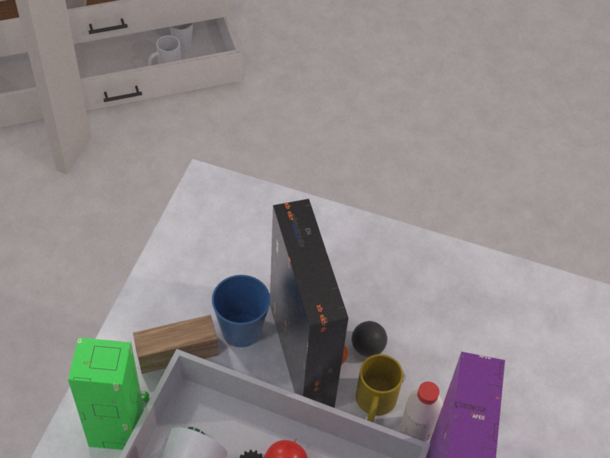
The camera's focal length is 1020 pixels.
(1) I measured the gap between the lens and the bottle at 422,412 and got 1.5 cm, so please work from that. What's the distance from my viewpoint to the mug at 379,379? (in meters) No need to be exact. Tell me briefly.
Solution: Approximately 1.6 meters.
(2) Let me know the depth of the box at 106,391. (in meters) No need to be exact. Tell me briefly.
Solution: The depth is 1.4 meters.
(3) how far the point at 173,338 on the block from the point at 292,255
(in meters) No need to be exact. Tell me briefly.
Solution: ~0.3 meters
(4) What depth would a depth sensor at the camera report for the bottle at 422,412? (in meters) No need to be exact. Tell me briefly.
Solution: 1.5 cm can't be right. It looks like about 1.5 meters.
